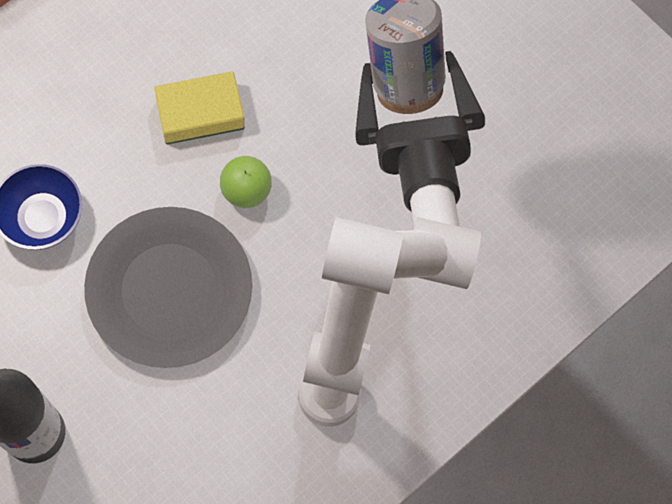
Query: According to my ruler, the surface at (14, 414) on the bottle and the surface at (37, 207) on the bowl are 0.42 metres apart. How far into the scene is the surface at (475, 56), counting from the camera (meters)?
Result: 1.87 metres.
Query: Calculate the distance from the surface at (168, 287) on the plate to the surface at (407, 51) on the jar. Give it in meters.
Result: 0.5 metres.
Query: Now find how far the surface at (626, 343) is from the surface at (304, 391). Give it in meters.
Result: 1.05 metres.
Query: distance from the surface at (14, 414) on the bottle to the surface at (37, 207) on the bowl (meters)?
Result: 0.42 metres.
